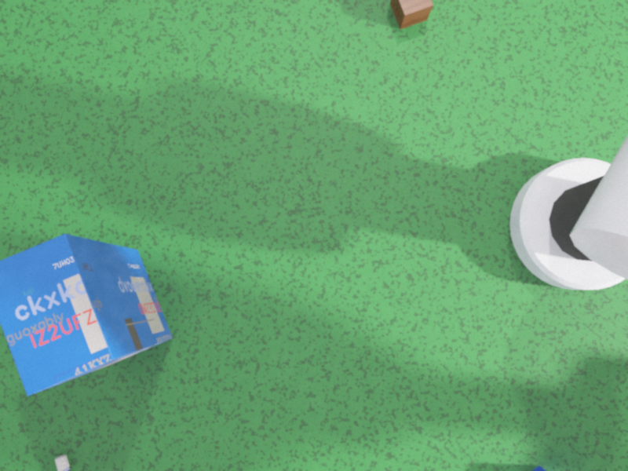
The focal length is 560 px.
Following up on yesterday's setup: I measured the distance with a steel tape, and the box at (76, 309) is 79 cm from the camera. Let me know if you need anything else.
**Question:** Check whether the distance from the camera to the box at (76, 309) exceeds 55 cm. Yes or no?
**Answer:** Yes

